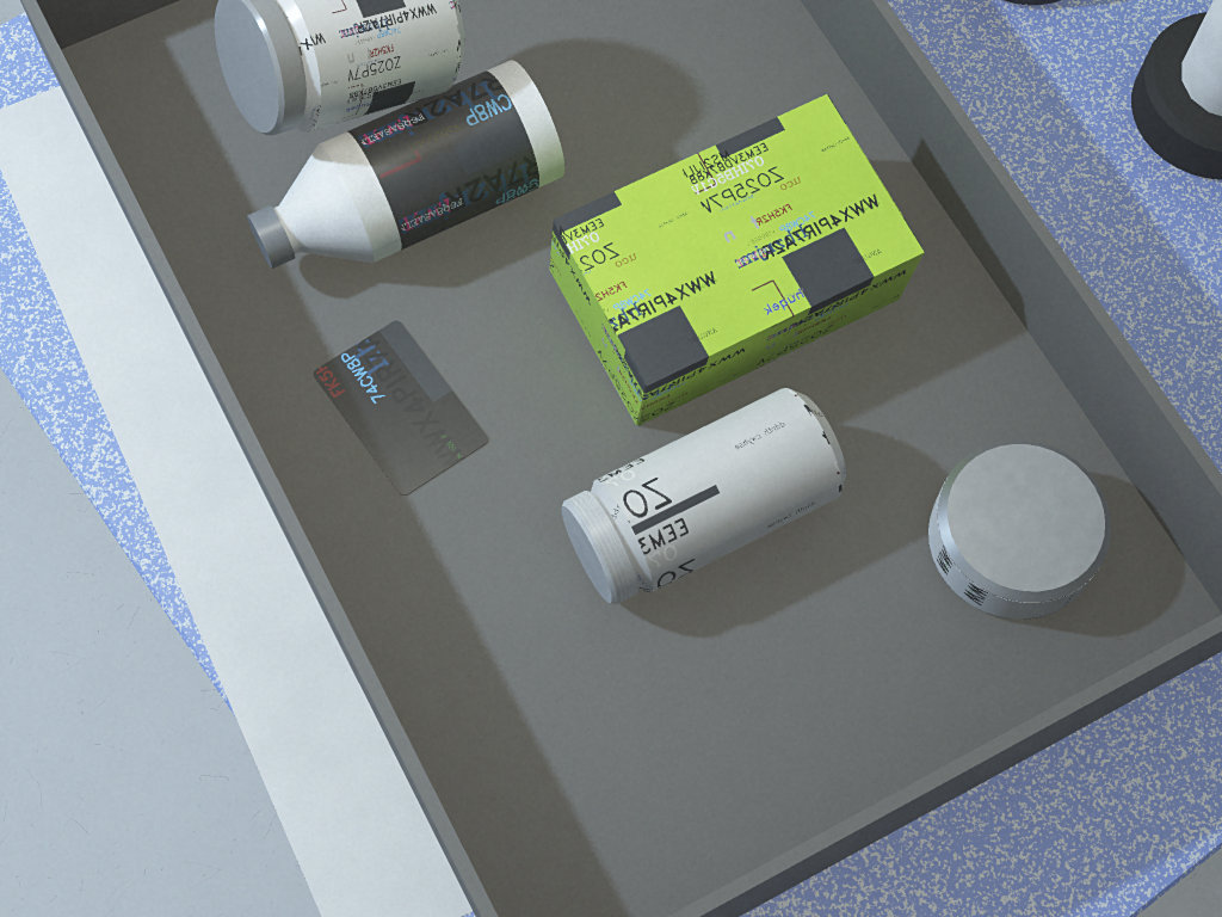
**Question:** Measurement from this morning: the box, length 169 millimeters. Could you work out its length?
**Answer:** 169 millimeters

